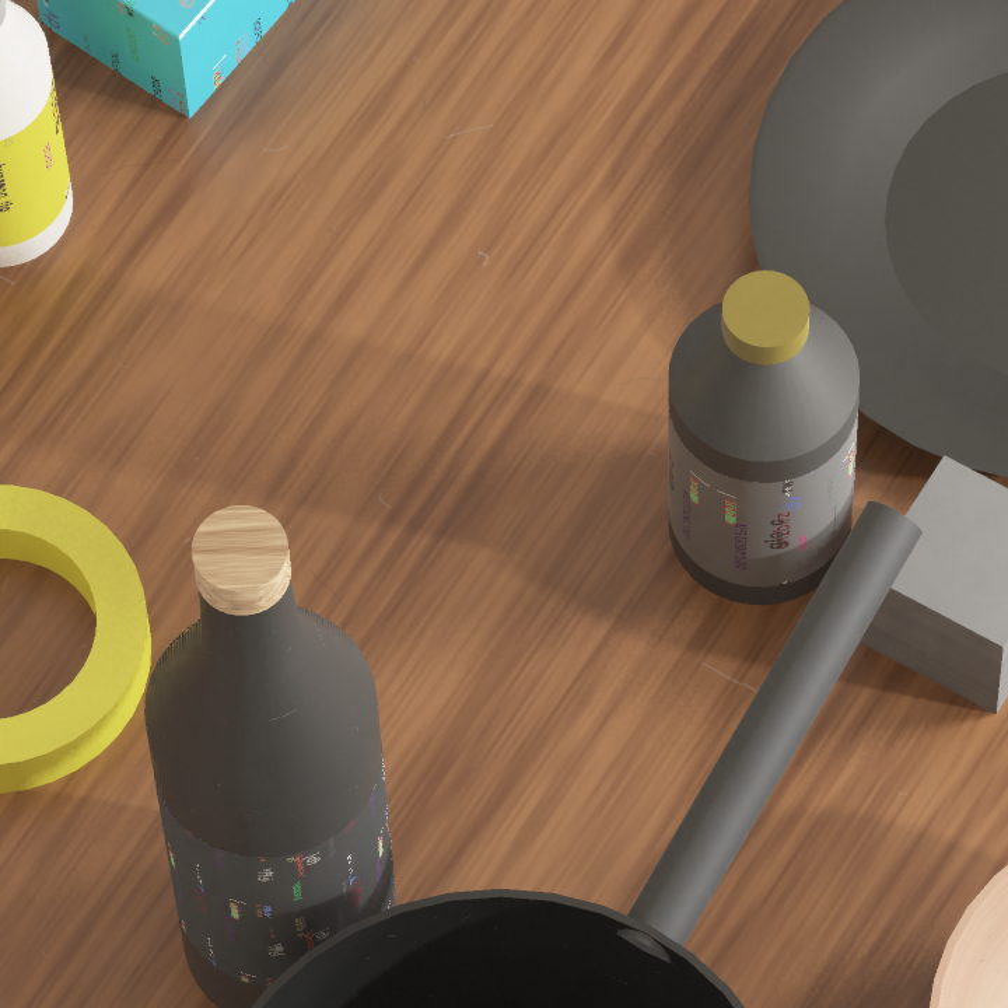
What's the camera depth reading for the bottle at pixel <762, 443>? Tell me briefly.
2.23 m from the camera.
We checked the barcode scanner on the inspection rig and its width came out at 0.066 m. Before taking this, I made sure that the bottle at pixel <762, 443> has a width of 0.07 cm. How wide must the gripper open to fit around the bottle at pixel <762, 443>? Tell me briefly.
That 0.07 cm doesn't fit this picture. I'd estimate 0.07 m.
